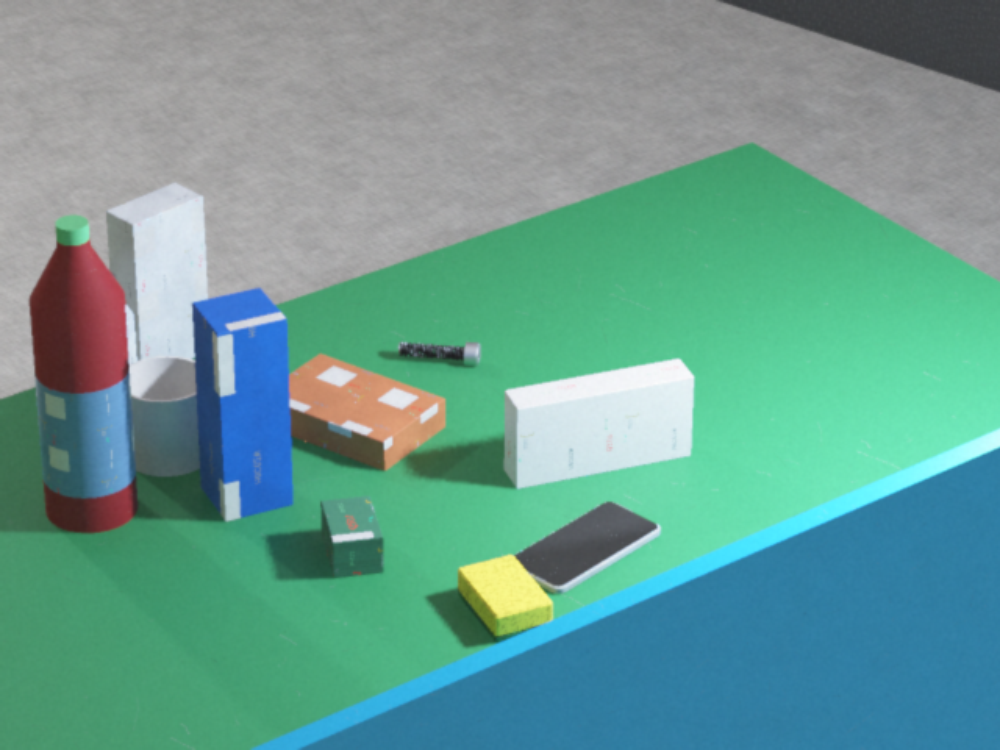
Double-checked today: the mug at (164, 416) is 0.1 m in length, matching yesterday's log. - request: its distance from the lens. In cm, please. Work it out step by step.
Physical size = 10.0 cm (your figure)
Edge pixels: (161, 356), (167, 475)
Apparent size = √((167 − 161)² + (475 − 356)²) = 119 px
Focal length ≈ 3300 px
Depth = focal length × physical size ÷ apparent size = 3300 × 10.0 ÷ 119 = 277.3 cm
